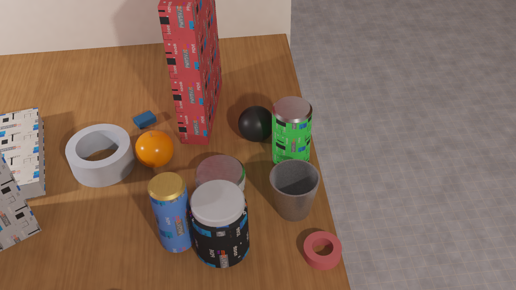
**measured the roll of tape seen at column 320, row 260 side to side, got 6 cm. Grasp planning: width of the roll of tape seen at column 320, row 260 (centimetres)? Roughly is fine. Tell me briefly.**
6 cm wide.

